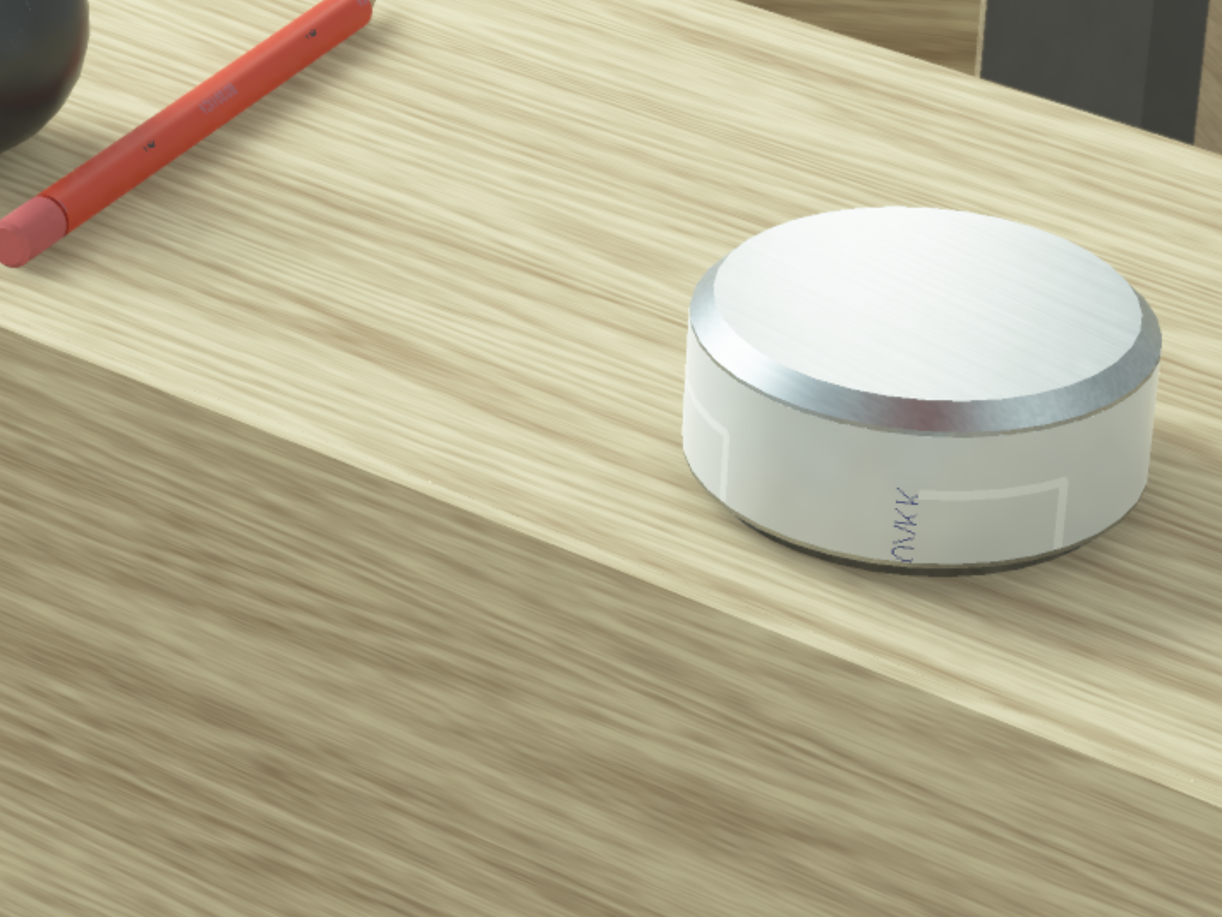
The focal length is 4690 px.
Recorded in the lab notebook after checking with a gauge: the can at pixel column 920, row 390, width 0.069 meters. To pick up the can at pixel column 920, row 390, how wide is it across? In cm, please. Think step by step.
Physical span = 6.9 cm (from the question)
No estimate is needed, so the answer is 6.9 cm.
